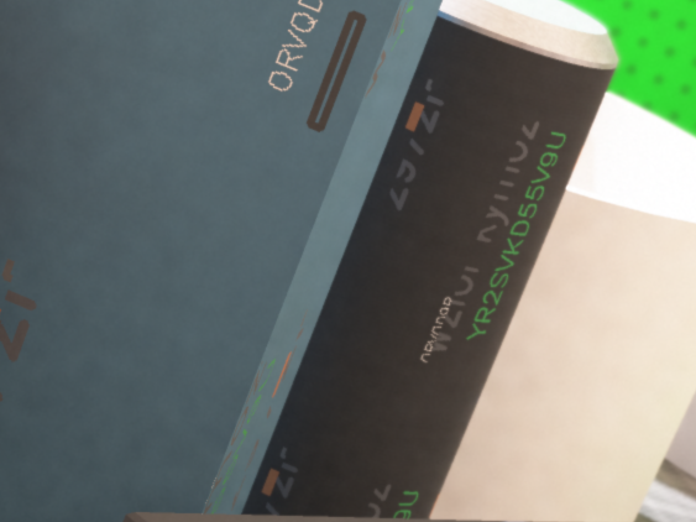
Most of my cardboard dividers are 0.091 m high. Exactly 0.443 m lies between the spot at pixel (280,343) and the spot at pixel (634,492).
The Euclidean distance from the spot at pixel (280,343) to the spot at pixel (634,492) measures 0.443 m.
